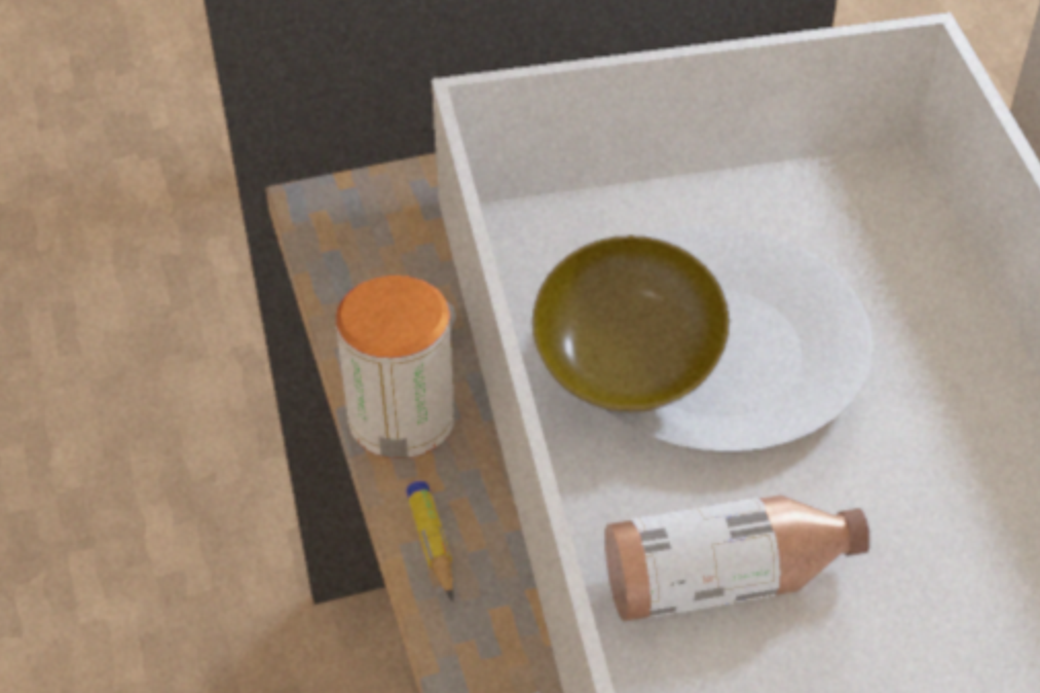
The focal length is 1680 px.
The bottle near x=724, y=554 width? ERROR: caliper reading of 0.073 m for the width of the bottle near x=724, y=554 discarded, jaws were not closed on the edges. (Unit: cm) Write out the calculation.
Distance from the camera ~ 105.0 cm
Edge pixels: (731, 505), (746, 598)
Size in pixels = sqrt((746 - 731)**2 + (598 - 505)**2) = 94 px
Real size = distance from the camera * size in pixels / focal length = 105.0 * 94 / 1680 = 5.9 cm
